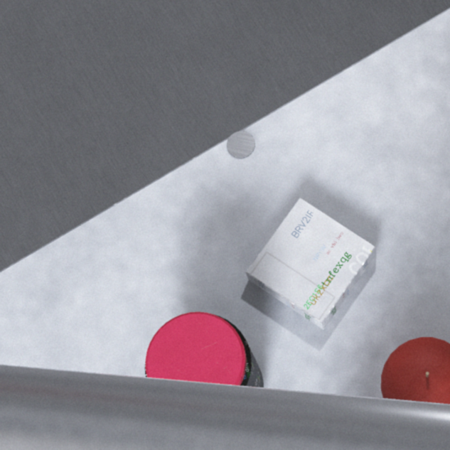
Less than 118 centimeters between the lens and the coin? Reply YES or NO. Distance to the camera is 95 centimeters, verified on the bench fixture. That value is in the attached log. YES
